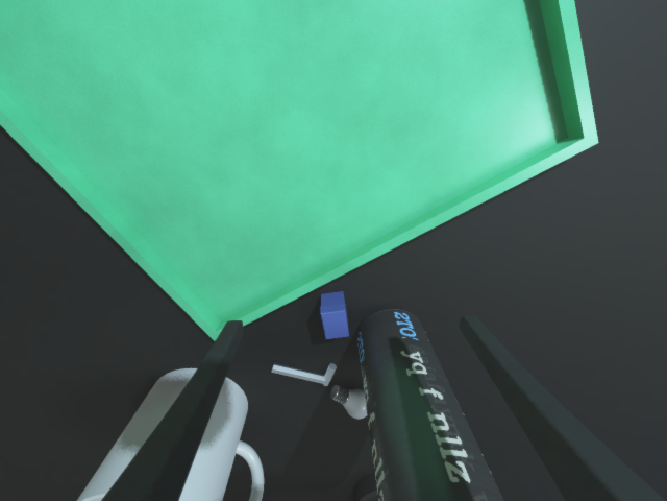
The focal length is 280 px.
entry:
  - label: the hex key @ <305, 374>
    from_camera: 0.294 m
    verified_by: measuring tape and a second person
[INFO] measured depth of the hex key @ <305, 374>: 0.294 m
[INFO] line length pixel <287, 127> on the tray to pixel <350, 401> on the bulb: 0.266 m
